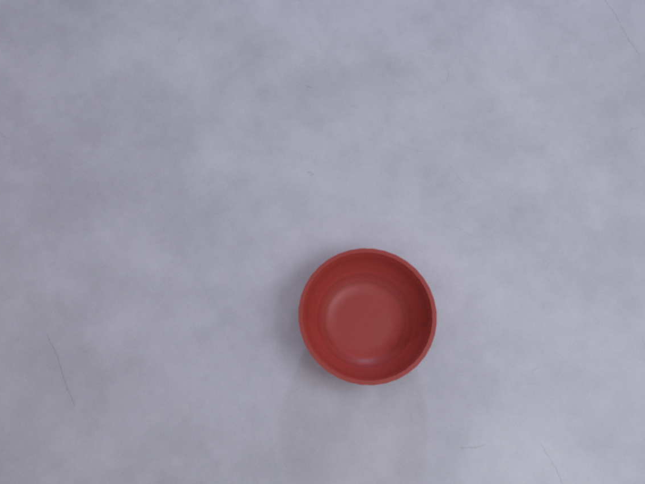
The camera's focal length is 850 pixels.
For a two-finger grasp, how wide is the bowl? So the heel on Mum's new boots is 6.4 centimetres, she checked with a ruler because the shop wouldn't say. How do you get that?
Depth ~ 58.0 cm
Edges: (298, 316), (436, 316)
Size in pixels = 436 - 298 = 138 px
Physical size = depth * size in pixels / focal length = 58.0 * 138 / 850 = 9.4 cm
